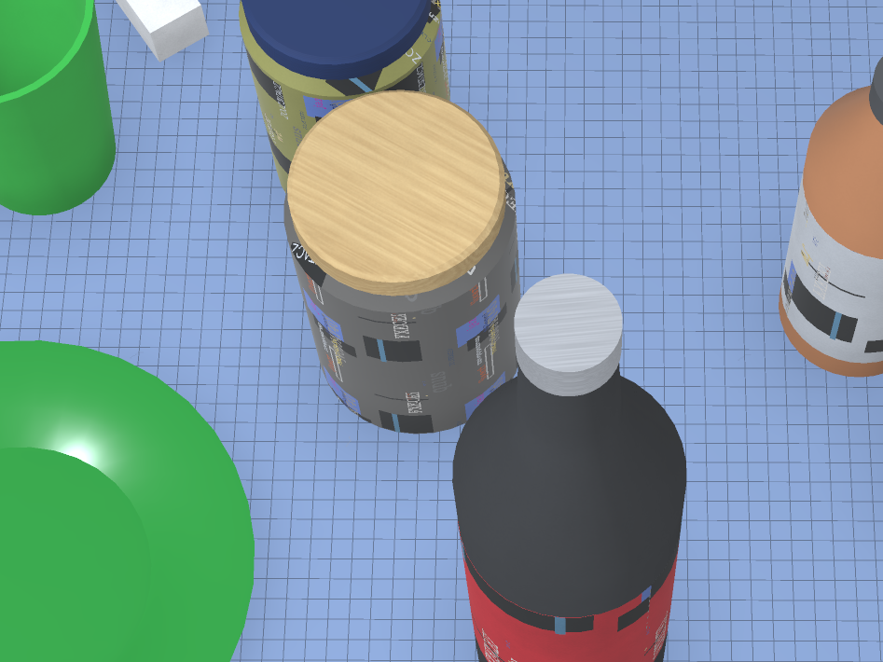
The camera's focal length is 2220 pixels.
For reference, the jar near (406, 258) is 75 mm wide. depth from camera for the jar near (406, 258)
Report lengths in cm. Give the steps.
Physical span = 7.5 cm (given)
Edges: (295, 268), (518, 255)
Span in the image = √((518 − 295)² + (268 − 255)²) = 223 px
Depth = focal length × physical span ÷ span in the image = 2220 × 7.5 ÷ 223 = 74.7 cm
